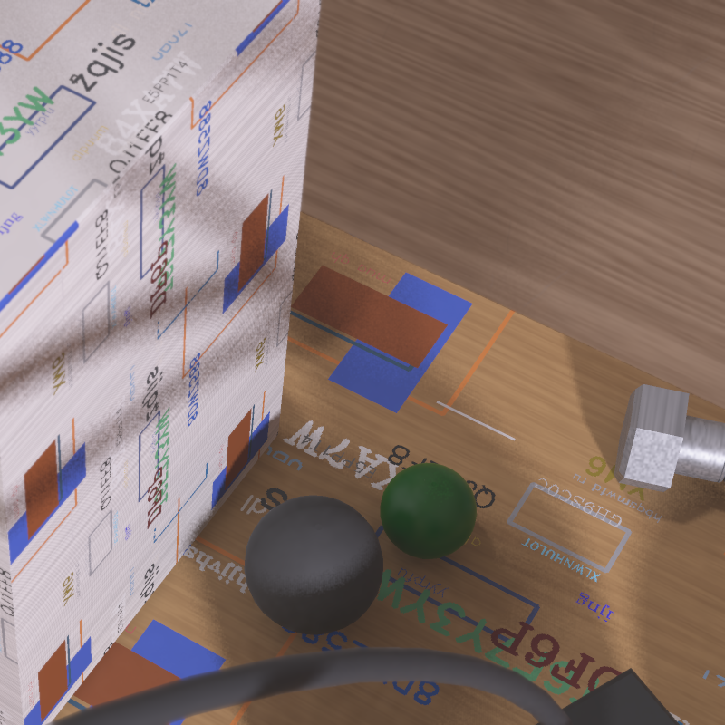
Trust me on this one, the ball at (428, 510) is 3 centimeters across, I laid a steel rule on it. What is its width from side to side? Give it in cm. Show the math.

Physical size ~ 3.0 cm (from the question)
So the width is 3.0 cm.
